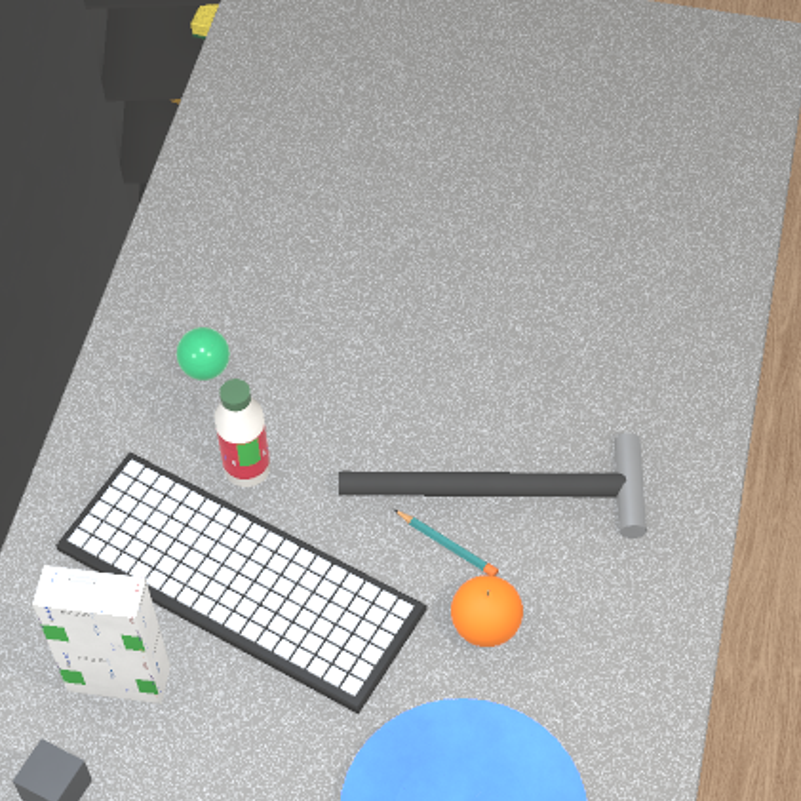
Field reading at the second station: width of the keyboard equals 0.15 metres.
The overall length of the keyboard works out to 0.42 metres.
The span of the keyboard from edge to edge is 0.15 metres.
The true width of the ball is 0.06 metres.
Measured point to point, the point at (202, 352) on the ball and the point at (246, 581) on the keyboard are 0.31 metres apart.
